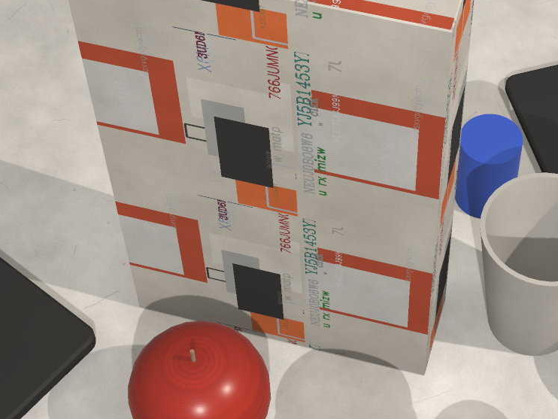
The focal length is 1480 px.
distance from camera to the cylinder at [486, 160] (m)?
0.928

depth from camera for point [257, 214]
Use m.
0.818

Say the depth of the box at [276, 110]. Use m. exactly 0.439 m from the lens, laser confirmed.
0.439

